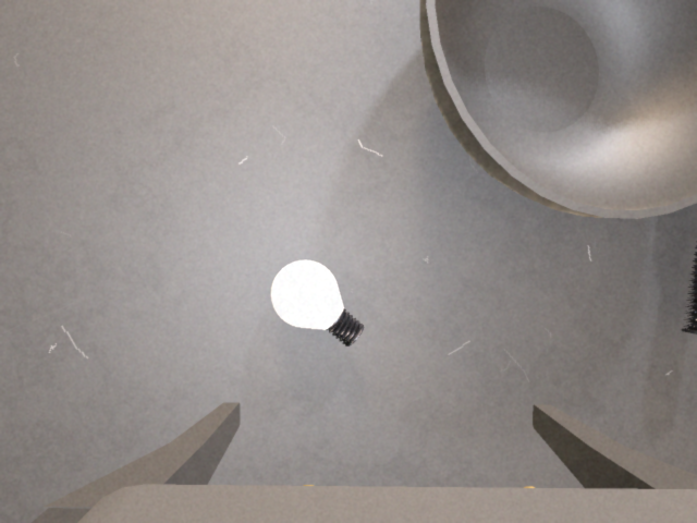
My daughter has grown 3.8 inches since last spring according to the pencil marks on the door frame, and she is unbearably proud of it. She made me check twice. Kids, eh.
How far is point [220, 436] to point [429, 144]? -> 5.8 inches
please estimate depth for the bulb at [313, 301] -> 6.2 inches
